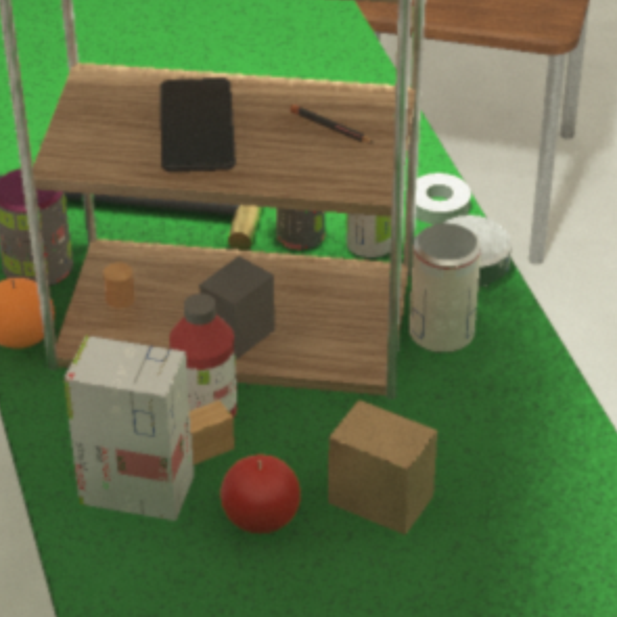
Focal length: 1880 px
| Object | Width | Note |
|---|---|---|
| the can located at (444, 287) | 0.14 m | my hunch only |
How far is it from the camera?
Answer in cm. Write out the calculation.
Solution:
True size ≈ 6.2 cm
Edge pixels: (413, 286), (475, 290)
Size in pixels = sqrt((475 - 413)^2 + (290 - 286)^2) = 62 px
Distance = focal length * true size / size in pixels = 1880 * 6.2 / 62 = 188.0 cm
